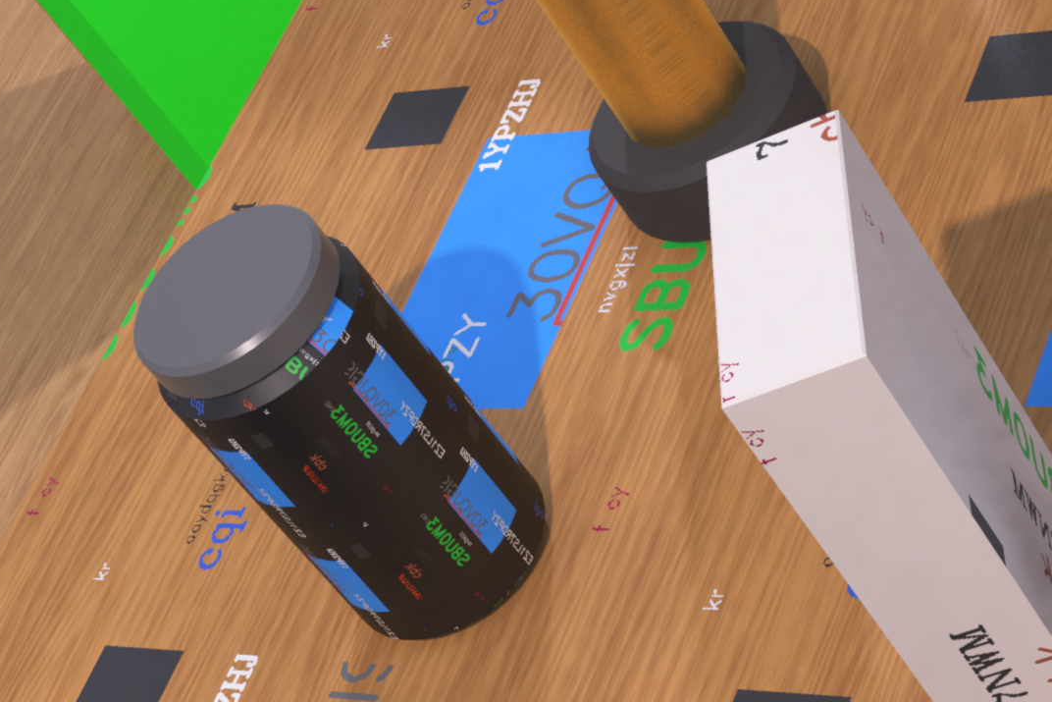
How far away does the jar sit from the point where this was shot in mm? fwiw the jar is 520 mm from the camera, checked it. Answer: 520 mm
